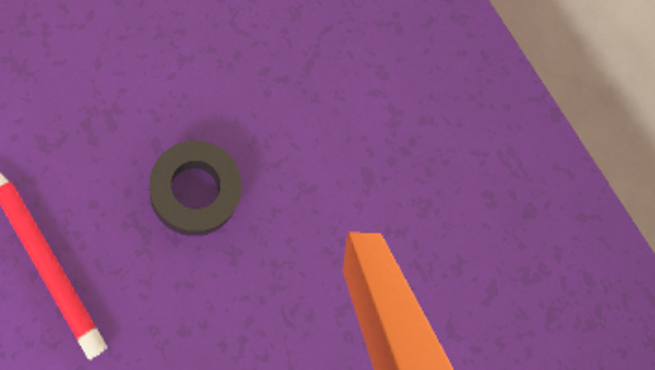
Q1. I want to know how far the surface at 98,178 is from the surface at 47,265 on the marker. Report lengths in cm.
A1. About 6.6 cm.

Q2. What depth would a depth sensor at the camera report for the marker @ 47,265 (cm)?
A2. About 39 cm.

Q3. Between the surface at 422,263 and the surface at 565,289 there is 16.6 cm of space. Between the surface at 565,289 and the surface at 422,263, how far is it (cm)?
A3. 16.6 cm.

